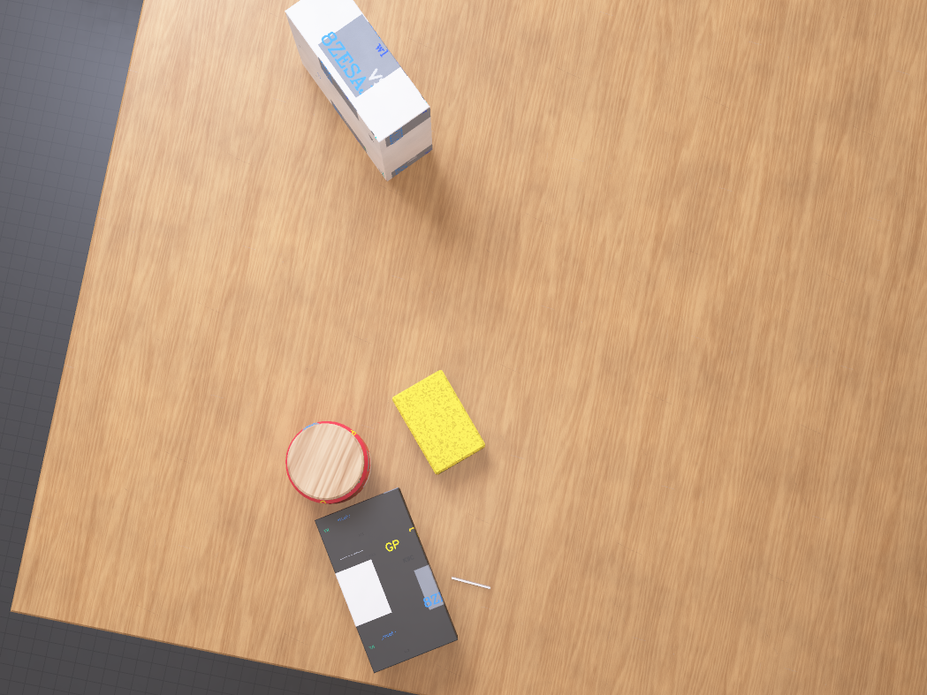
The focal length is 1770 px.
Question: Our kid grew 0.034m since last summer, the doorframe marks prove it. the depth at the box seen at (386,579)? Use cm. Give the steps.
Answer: Physical span: about 16.5 cm
Edge pixels: (356, 503), (416, 655)
Apparent span = sqrt((416 - 356)^2 + (655 - 503)^2) = 163 px
Distance = focal length * physical span / apparent span = 1770 * 16.5 / 163 = 179.2 cm
